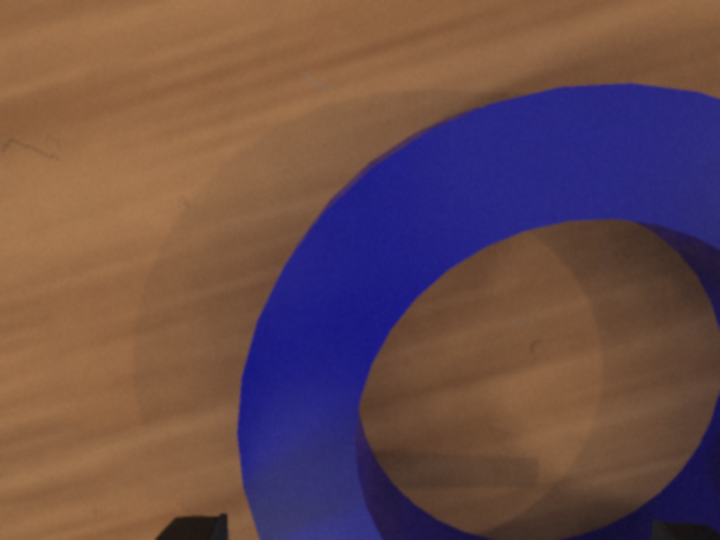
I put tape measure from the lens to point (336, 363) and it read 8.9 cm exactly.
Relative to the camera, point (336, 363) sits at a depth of 8.9 cm.
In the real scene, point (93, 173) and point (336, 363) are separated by 5.9 cm, point to point.
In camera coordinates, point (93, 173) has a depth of 10.6 cm.
